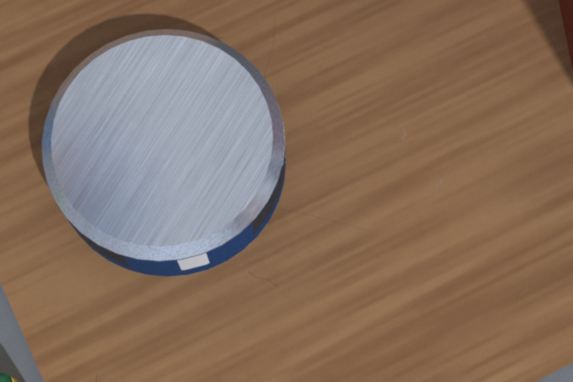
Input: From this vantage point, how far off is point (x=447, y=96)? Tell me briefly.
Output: About 46.3 cm from the camera.
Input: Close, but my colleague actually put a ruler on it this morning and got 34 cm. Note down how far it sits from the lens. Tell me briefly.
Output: Depth: 34 cm.
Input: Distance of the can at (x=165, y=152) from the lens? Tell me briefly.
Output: The depth is 31 cm.
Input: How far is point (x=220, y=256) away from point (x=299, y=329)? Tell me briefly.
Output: 2.9 cm
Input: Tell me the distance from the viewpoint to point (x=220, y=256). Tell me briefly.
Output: Depth: 31.7 cm.
